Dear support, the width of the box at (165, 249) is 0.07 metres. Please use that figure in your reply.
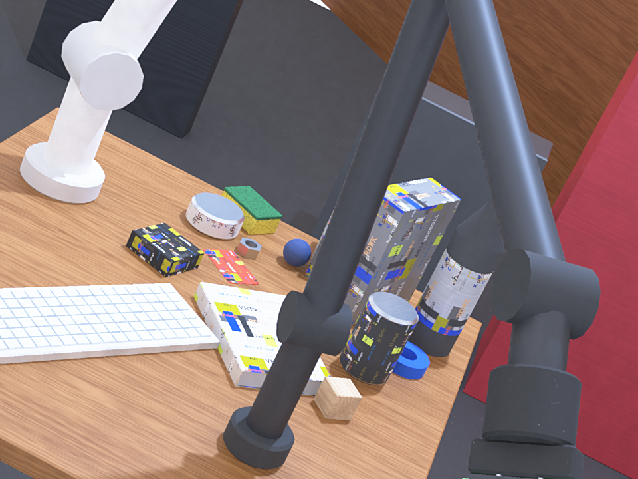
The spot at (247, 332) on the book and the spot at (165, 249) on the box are 0.14 metres apart.
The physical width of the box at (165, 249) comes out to 0.07 metres.
